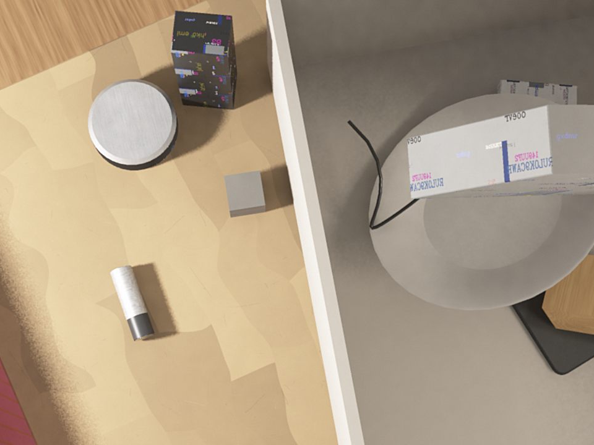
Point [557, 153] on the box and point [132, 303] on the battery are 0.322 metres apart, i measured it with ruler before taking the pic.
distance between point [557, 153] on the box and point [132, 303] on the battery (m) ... 0.322
